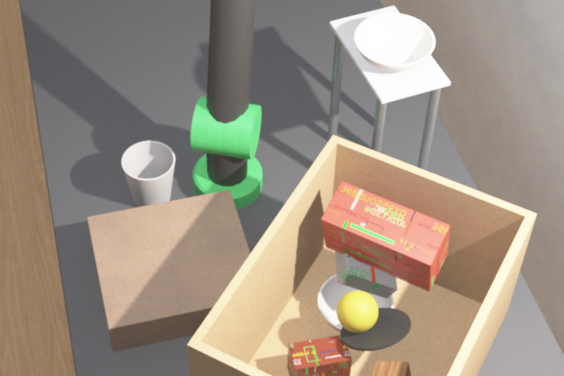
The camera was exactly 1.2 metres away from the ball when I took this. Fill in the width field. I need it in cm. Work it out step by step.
Distance from the camera ≈ 120.0 cm, as given
Edge pixels: (336, 311), (377, 311)
Size in pixels = 377 − 336 = 41 px
Focal length ≈ 1080 px
True size = distance from the camera × size in pixels ÷ focal length = 120.0 × 41 ÷ 1080 = 4.6 cm
